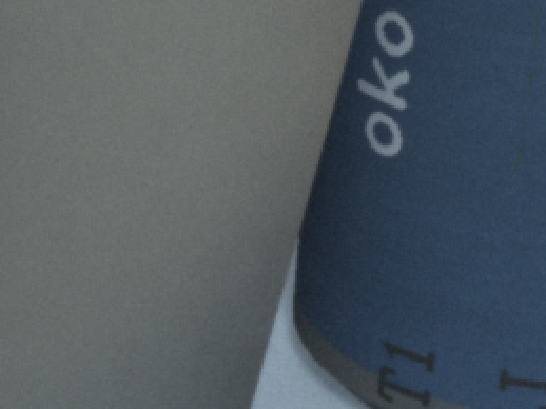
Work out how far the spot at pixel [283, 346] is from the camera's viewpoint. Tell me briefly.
273 millimeters, roughly.
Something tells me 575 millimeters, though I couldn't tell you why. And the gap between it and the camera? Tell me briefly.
That's 273 millimeters.
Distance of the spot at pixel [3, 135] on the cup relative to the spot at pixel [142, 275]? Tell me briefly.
~24 millimeters
